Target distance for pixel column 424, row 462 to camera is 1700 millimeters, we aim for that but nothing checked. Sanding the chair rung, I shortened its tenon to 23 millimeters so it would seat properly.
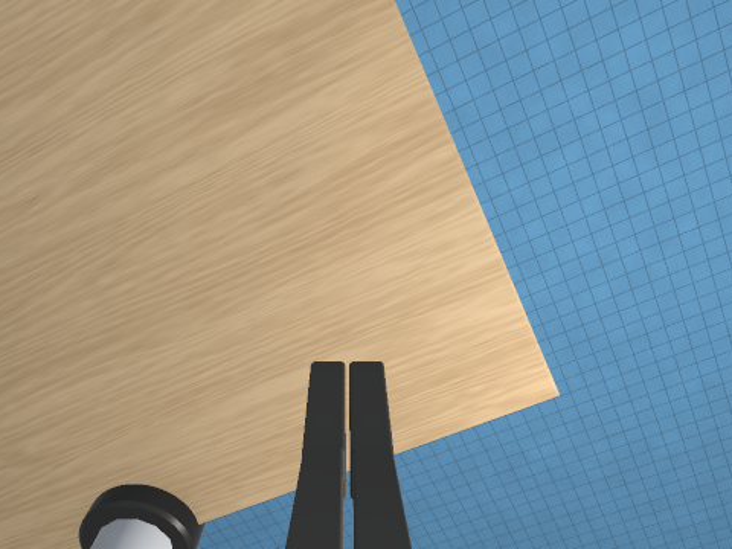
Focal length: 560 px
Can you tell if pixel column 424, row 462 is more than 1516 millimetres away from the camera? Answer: No
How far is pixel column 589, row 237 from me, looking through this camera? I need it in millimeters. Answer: 1037 millimetres
